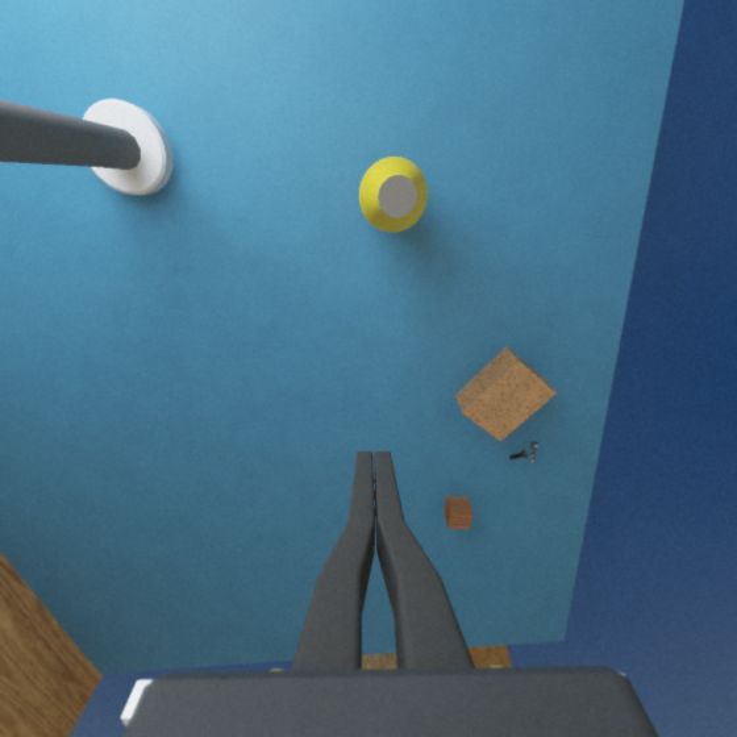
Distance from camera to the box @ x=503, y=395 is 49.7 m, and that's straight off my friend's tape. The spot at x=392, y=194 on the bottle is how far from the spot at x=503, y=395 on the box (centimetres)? around 32 centimeters
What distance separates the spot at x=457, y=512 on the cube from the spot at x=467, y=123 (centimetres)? around 55.5 centimeters
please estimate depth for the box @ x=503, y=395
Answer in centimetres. I think there's been a mix-up: it looks like 49.7 centimeters, not 49.7 m.
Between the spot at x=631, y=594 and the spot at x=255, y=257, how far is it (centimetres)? around 236.6 centimeters
